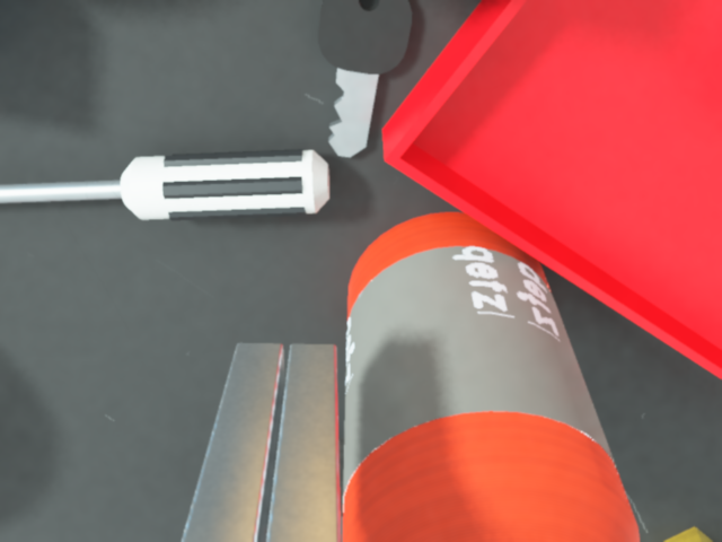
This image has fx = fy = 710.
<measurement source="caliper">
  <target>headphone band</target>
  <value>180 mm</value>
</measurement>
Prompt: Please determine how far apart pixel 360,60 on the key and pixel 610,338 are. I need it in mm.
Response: Around 102 mm.

